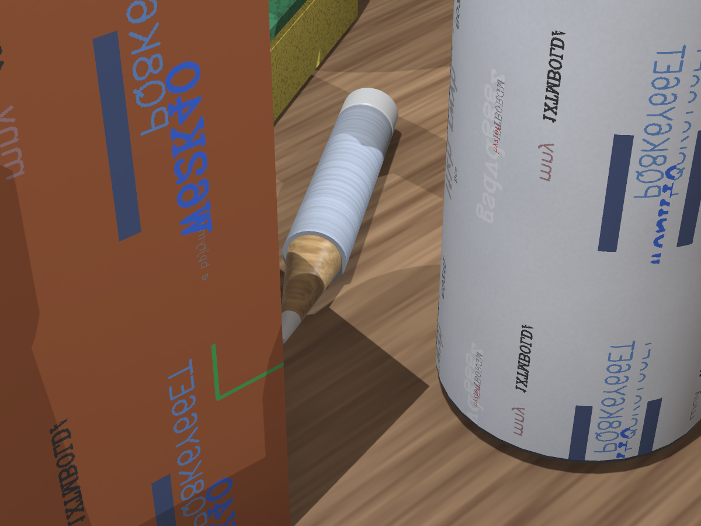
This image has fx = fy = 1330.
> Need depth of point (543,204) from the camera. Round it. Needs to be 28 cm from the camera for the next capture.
26 cm or so.
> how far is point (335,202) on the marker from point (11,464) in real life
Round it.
Around 15 cm.
